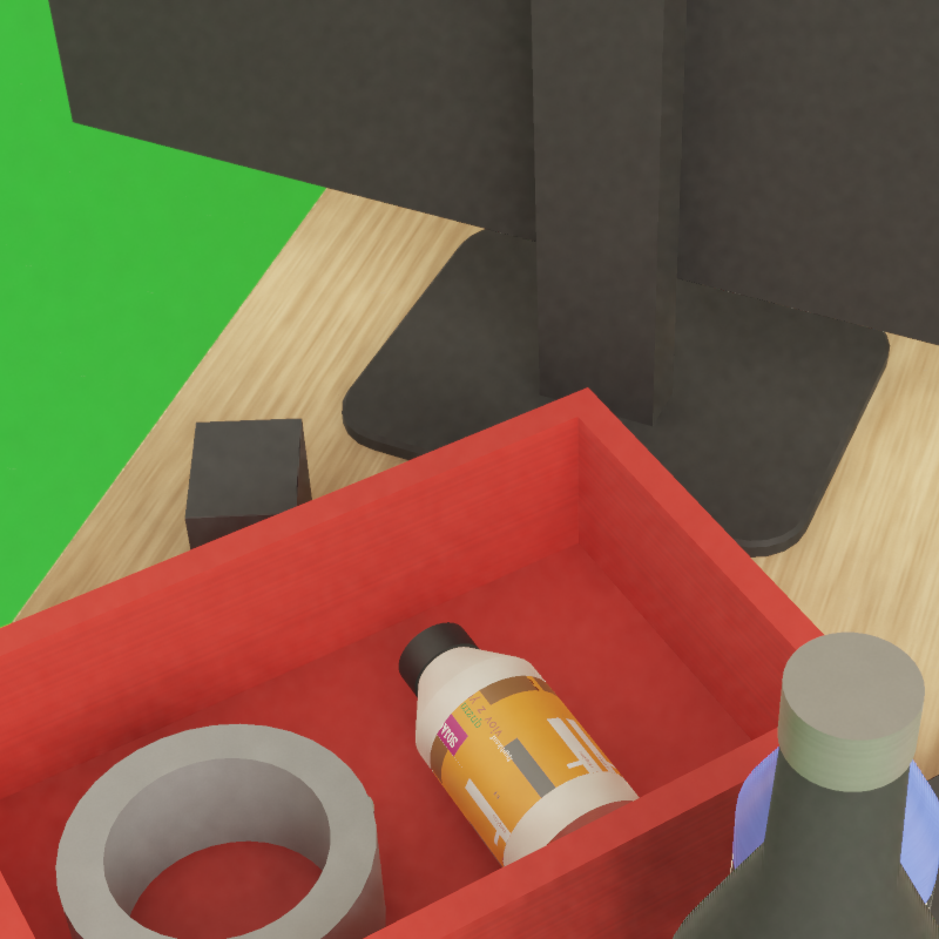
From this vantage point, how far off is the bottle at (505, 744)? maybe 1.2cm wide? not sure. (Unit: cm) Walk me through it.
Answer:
Physical span ≈ 5.2 cm
Endpoints: (439, 781), (556, 695)
Apparent span = √((556 - 439)² + (781 - 695)²) = 145 px
Focal length ≈ 2090 px
Distance from the camera = focal length · physical span / apparent span = 2090 · 5.2 / 145 = 75.0 cm
